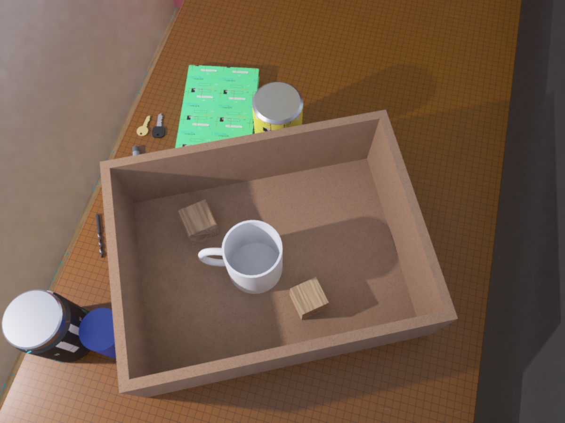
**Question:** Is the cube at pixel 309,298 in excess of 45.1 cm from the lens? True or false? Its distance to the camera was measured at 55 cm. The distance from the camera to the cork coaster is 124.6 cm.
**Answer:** True

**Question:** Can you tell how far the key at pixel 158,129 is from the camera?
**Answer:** About 66.8 cm

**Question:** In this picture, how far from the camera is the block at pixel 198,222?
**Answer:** About 58 cm

